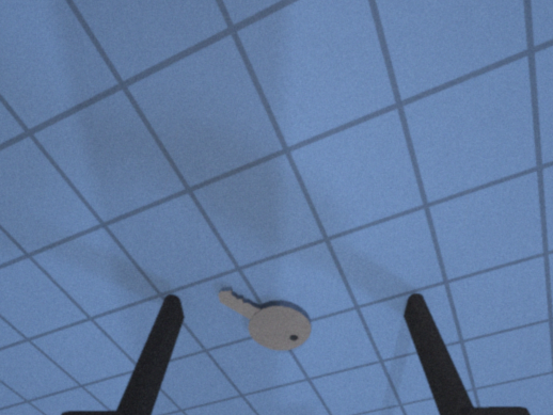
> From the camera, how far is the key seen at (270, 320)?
5.8 in.
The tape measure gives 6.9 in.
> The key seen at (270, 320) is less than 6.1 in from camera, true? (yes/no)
No.
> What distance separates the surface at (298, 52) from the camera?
4.7 in.
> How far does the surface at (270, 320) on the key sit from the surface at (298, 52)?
5 in.
